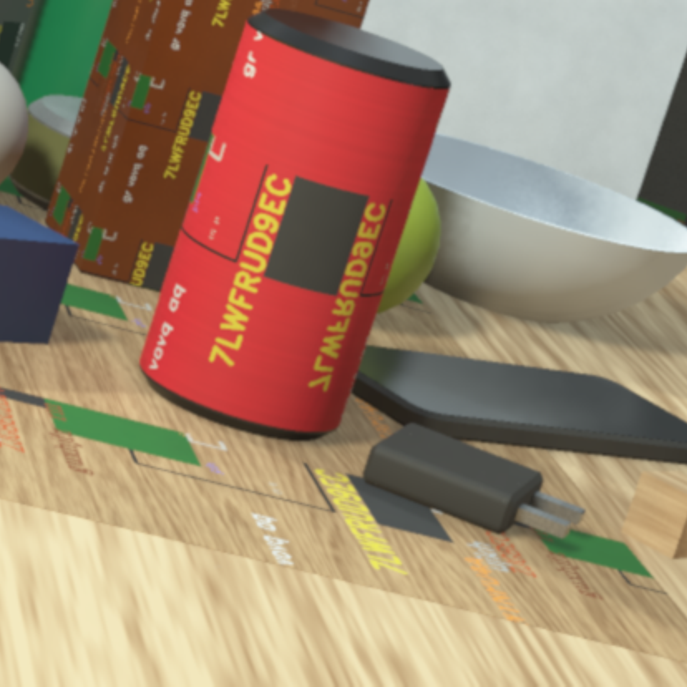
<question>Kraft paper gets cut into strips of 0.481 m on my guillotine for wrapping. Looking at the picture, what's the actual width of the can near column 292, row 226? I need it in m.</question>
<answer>About 0.065 m across.</answer>
